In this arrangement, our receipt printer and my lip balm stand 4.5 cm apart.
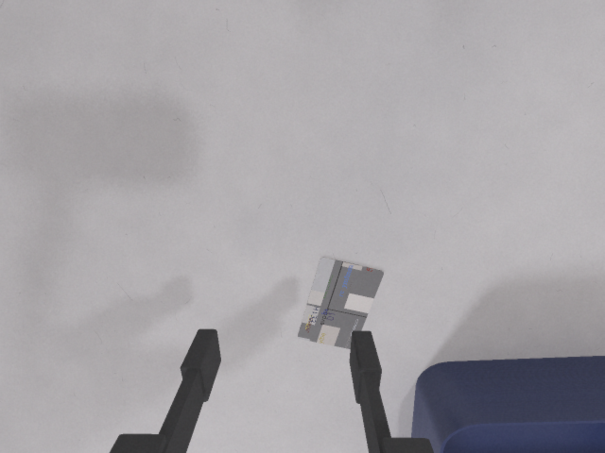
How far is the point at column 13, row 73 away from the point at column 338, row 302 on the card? about 28.2 cm
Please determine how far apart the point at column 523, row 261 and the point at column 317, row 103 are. about 20.3 cm
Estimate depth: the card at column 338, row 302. about 25.4 cm
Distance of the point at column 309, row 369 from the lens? about 28.5 cm
